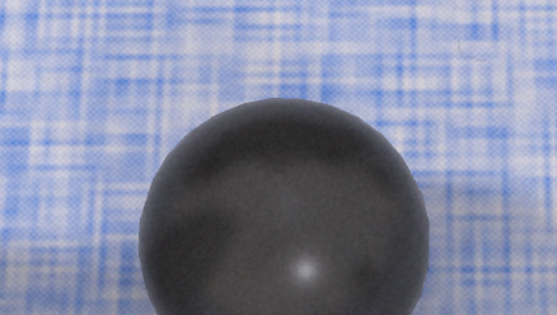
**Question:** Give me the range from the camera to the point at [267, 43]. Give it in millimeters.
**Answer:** 626 mm.

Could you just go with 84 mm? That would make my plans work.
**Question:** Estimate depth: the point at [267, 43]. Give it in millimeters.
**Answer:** 626 mm.

